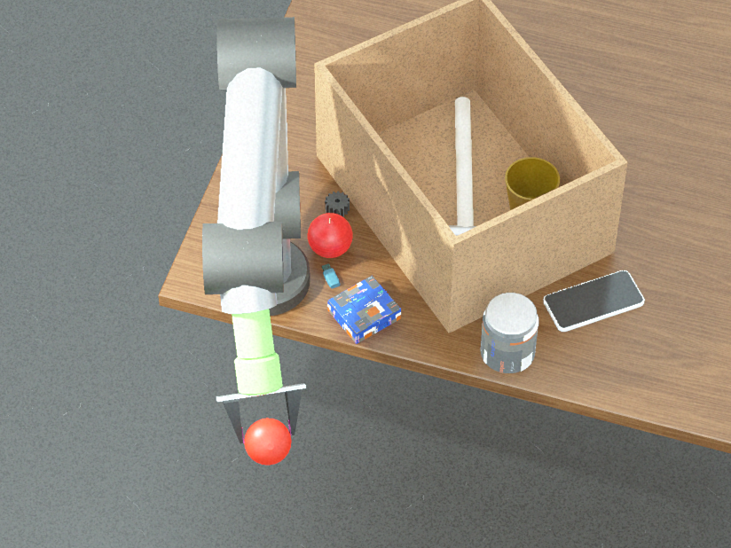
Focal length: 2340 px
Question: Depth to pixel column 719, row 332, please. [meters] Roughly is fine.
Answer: 3.5 metres

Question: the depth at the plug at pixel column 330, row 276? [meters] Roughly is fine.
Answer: 3.6 metres

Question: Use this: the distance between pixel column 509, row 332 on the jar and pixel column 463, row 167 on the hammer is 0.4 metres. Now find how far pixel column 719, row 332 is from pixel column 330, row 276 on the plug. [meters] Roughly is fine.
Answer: 0.6 metres

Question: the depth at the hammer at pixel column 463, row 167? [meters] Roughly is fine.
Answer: 3.8 metres

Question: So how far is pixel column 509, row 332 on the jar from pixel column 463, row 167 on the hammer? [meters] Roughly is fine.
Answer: 0.4 metres

